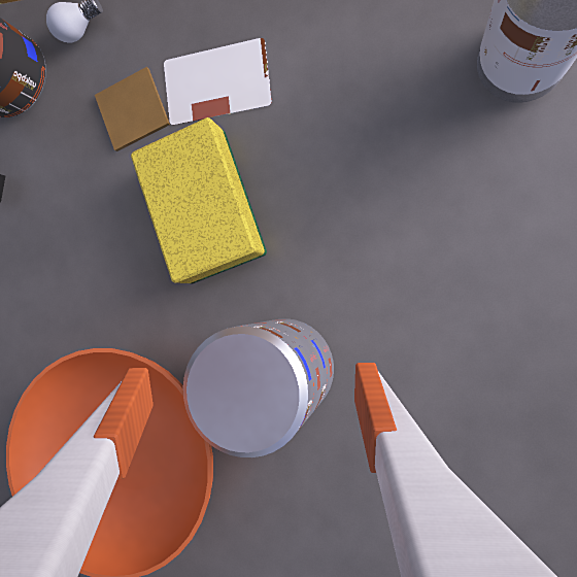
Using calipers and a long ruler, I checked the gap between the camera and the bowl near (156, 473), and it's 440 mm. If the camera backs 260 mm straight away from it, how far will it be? 700 mm
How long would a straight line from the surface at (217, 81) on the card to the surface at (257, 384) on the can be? 271 mm
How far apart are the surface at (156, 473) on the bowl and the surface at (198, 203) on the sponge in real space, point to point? 232 mm
